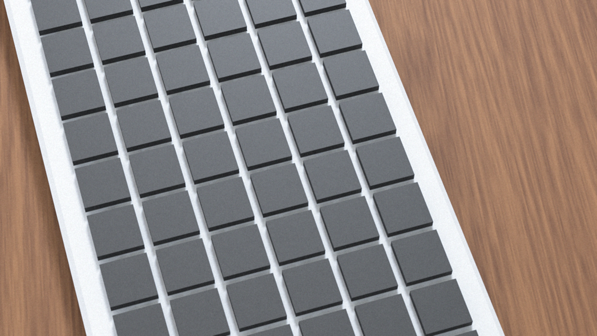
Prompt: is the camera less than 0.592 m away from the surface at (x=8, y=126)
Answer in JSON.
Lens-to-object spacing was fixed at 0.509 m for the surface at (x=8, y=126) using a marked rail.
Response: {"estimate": true}

